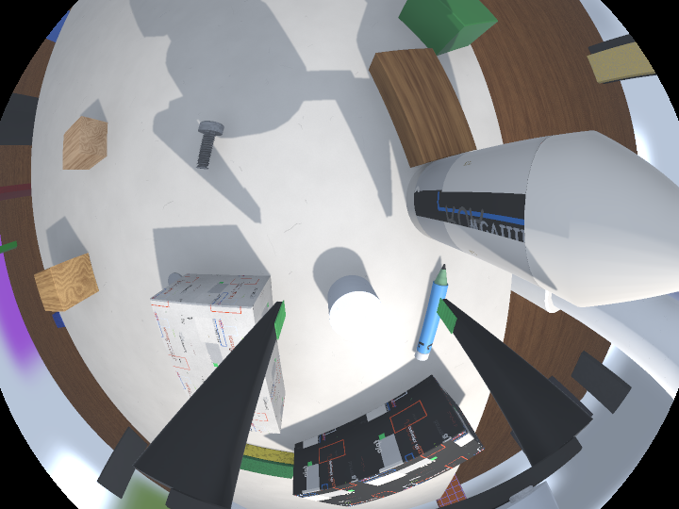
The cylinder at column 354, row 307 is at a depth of 0.144 m.
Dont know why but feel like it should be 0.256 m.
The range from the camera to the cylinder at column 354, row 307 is 0.144 m.
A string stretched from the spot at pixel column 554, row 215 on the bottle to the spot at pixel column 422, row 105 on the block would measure 0.117 m.
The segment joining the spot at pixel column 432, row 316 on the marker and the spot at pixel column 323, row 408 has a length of 0.153 m.
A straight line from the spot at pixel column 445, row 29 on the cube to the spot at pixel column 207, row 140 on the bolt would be 0.196 m long.
